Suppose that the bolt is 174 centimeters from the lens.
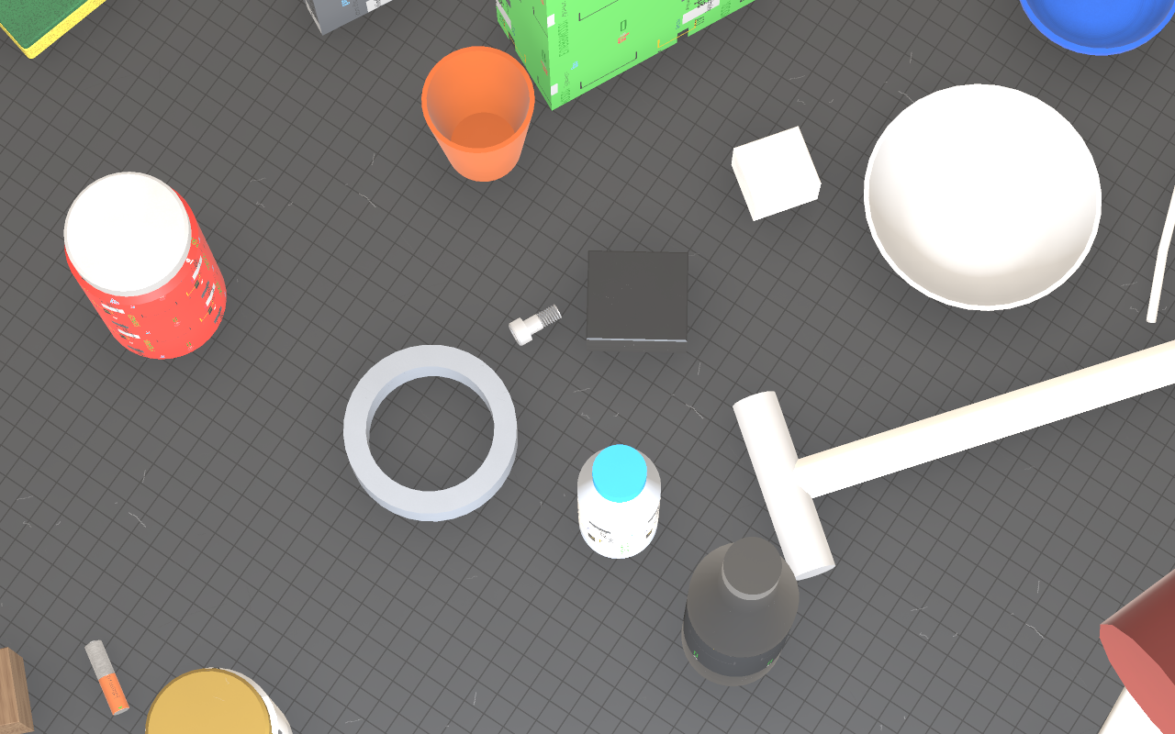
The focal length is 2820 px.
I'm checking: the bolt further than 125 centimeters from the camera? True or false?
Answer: True
